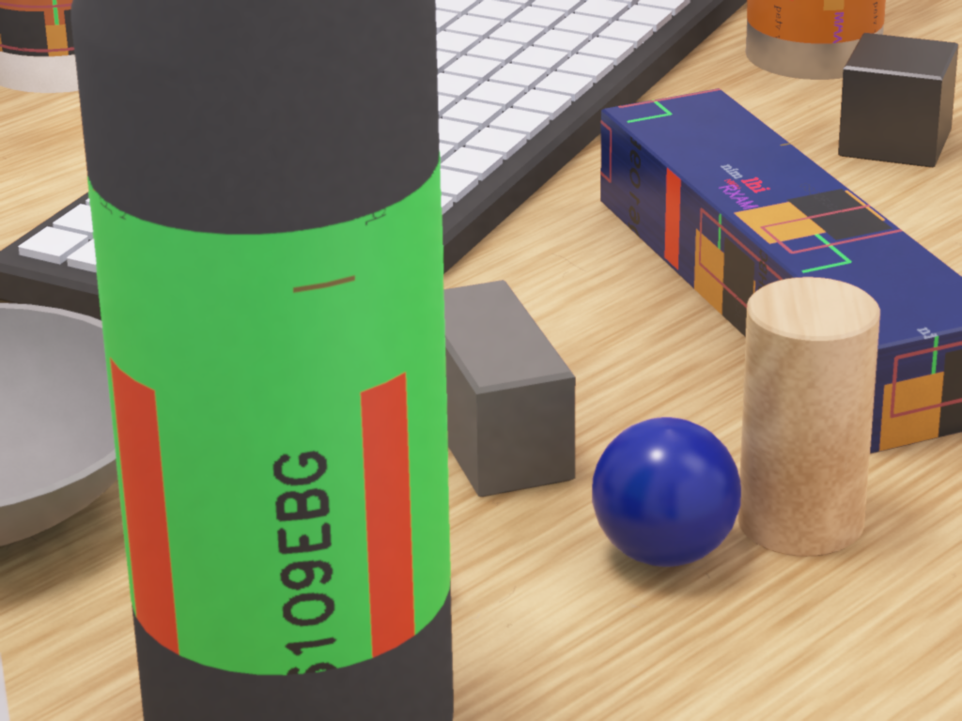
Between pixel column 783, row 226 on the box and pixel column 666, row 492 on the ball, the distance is 5.9 inches.
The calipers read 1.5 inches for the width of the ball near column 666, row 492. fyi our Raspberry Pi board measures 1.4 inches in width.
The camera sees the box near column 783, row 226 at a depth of 28.9 inches.
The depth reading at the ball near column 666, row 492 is 24.2 inches.
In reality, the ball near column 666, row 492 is 1.5 inches wide.
